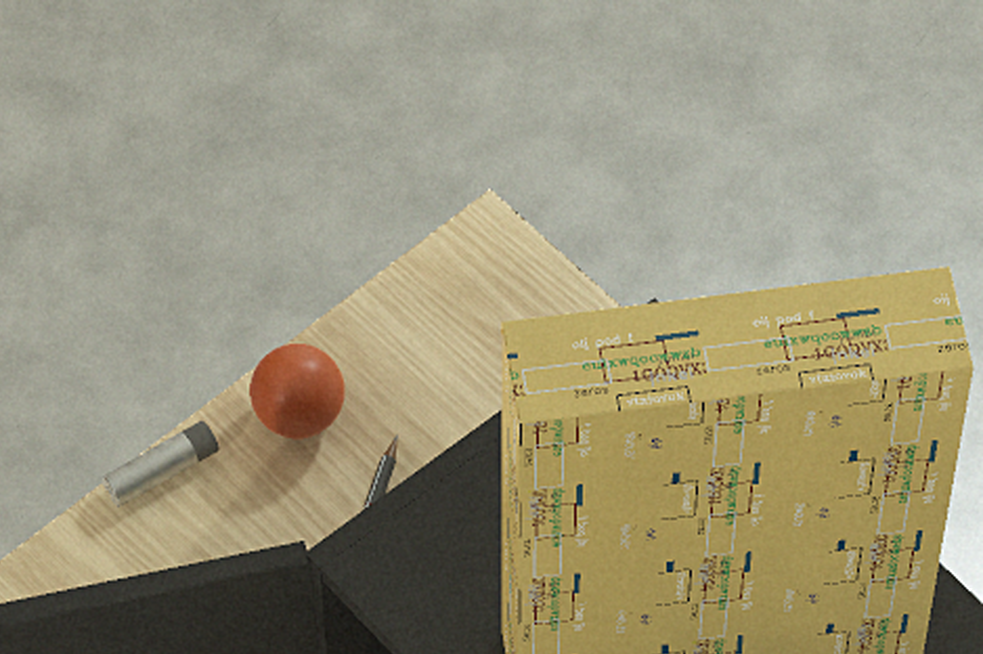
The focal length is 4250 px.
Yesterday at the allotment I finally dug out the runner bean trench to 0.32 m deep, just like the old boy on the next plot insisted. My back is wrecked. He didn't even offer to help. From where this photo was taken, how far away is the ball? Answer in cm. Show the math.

True size ≈ 5.4 cm
Edges: (250, 390), (342, 390)
Size in the image = 342 - 250 = 92 px
Distance = focal length · true size / size in the image = 4250 · 5.4 / 92 = 249.5 cm
